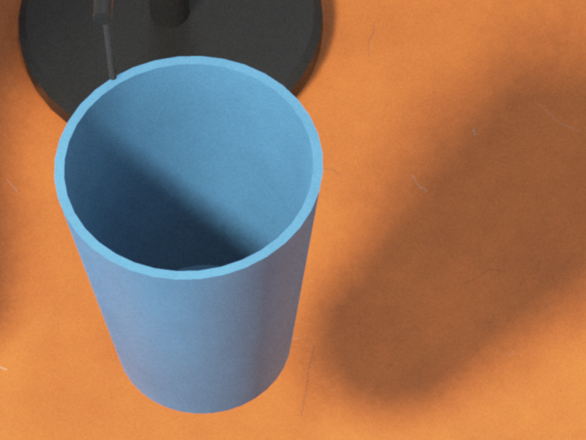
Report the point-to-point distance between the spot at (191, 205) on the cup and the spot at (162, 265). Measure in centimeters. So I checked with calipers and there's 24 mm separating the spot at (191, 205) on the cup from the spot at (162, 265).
2.4
